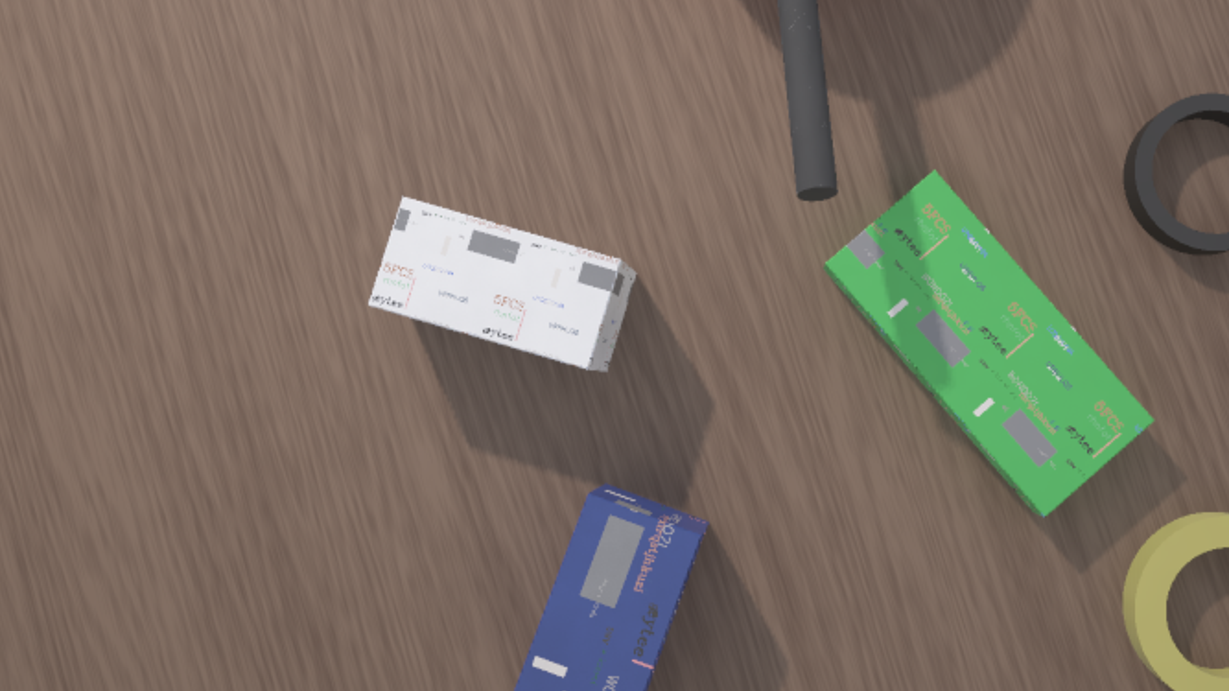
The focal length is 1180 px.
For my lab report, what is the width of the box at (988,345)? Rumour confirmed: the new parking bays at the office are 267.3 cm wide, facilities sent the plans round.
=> 8.9 cm
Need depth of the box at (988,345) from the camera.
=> 70 cm
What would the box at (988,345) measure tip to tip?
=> 19.7 cm
